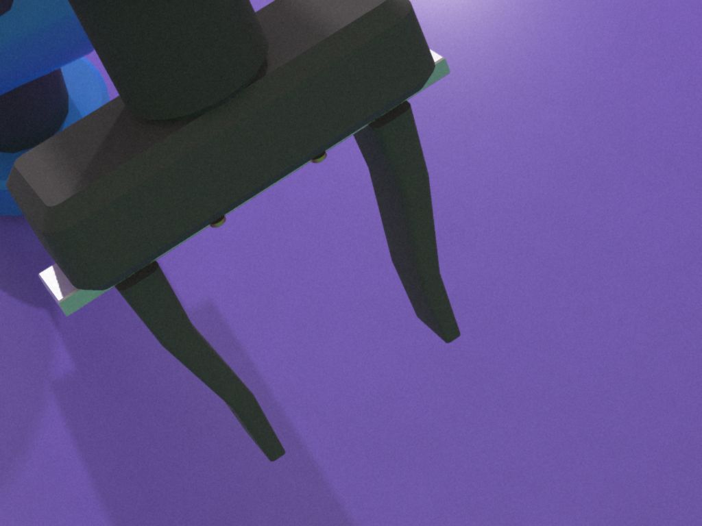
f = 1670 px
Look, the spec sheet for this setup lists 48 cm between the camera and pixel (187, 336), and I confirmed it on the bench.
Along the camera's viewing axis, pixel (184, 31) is 43 cm out.
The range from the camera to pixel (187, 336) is 48 cm.
